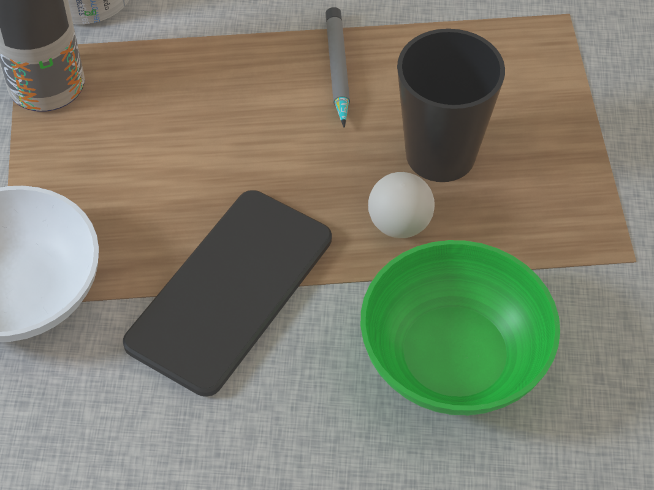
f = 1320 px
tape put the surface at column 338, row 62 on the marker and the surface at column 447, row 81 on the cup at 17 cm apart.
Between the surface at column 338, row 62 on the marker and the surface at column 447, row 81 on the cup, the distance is 17 cm.
